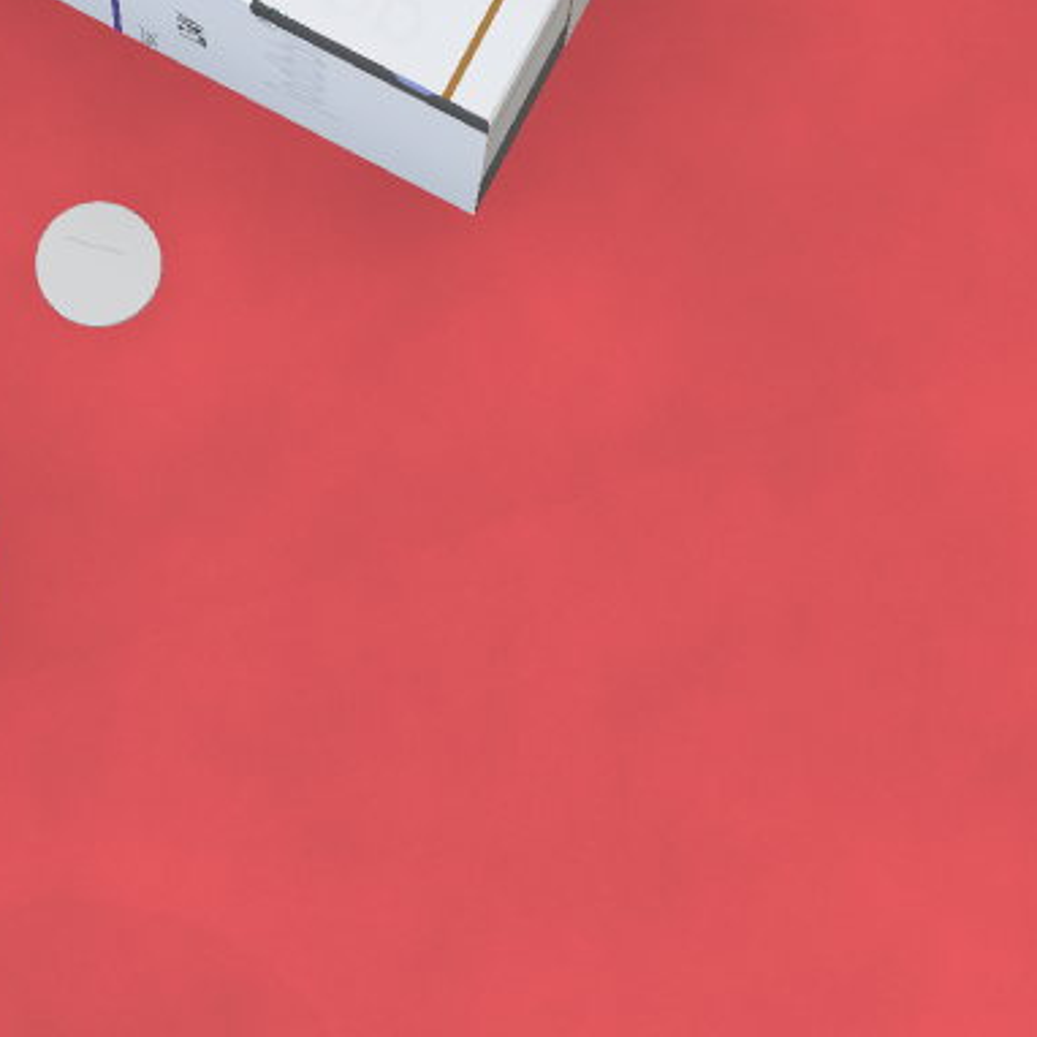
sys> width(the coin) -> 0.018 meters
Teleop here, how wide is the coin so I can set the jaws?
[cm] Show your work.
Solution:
True size = 1.8 cm (as stated)
There's nothing to calculate: the width is 1.8 cm.
